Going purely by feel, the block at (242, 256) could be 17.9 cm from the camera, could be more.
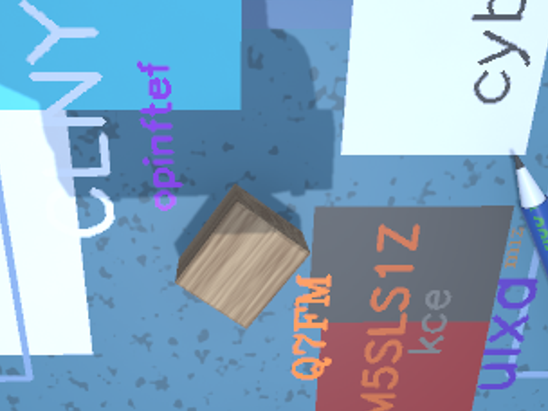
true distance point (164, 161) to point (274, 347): 9.7 cm
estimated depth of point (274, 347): 27.1 cm
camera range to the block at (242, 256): 22.7 cm
